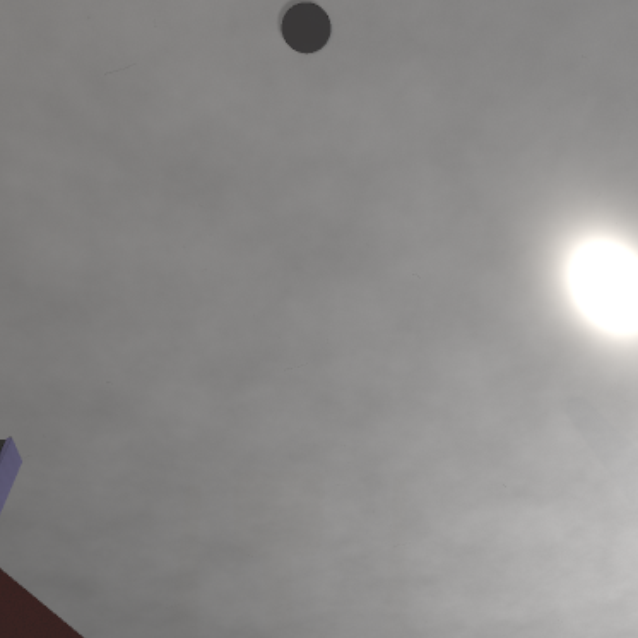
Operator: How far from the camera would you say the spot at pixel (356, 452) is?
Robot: About 542 millimetres.
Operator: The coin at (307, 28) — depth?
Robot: About 339 millimetres.
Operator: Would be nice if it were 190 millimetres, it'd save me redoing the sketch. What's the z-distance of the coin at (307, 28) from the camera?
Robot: About 339 millimetres.
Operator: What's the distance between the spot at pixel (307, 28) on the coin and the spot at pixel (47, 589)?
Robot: About 553 millimetres.
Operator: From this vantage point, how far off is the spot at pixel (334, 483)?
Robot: About 564 millimetres.
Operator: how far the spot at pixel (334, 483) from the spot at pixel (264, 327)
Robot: About 169 millimetres.
